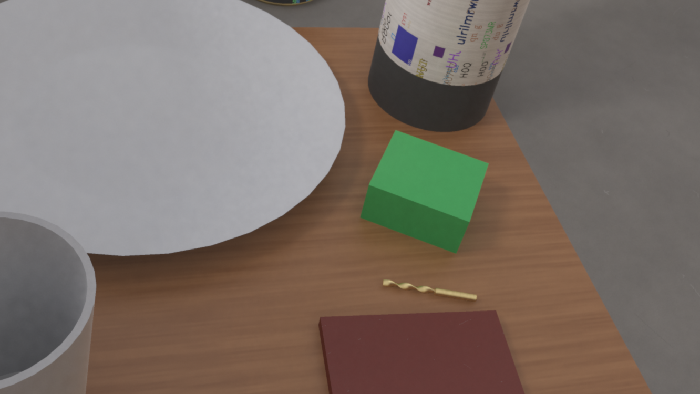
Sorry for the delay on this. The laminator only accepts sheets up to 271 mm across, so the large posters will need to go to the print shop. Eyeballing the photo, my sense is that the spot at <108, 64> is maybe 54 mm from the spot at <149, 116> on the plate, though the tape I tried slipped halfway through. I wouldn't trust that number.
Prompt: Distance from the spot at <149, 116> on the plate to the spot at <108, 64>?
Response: The spot at <149, 116> on the plate and the spot at <108, 64> are 57 mm apart.

